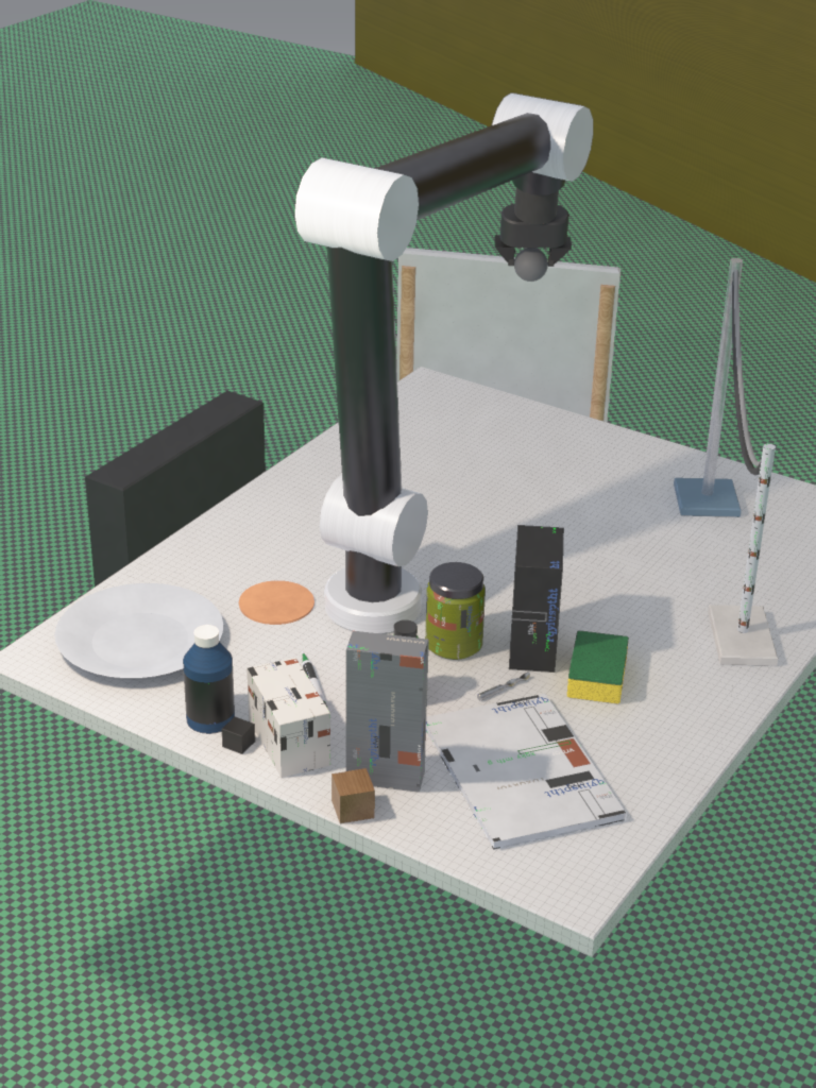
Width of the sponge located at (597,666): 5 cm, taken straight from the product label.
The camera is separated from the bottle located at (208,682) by 159 cm.
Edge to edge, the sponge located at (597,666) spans 5 cm.
